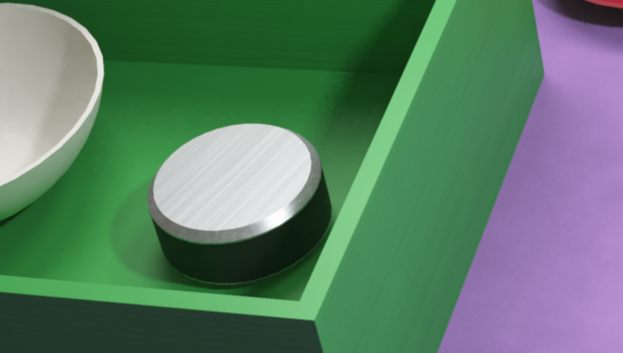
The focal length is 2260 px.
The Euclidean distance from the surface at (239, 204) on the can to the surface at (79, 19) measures 20.5 cm.
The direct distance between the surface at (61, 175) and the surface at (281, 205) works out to 13.1 cm.
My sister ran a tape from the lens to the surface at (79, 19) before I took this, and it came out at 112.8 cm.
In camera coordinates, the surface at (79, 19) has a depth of 112.8 cm.
